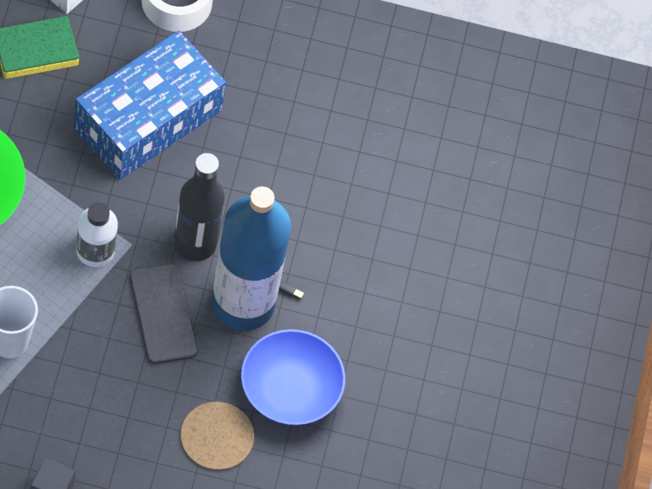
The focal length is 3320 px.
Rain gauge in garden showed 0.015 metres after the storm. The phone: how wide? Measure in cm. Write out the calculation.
Distance ≈ 453.2 cm
Opposite edges: (139, 319), (187, 308)
Apparent span = √((187 − 139)² + (319 − 308)²) = 49 px
Real span = distance × apparent span ÷ focal length = 453.2 × 49 ÷ 3320 = 6.7 cm
